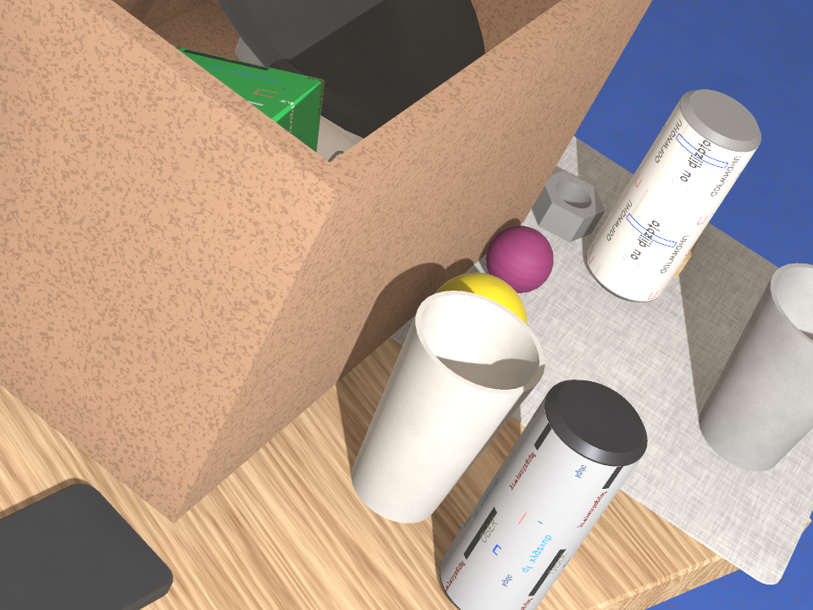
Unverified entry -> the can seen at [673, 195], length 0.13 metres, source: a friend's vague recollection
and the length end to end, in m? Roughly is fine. 0.14 metres
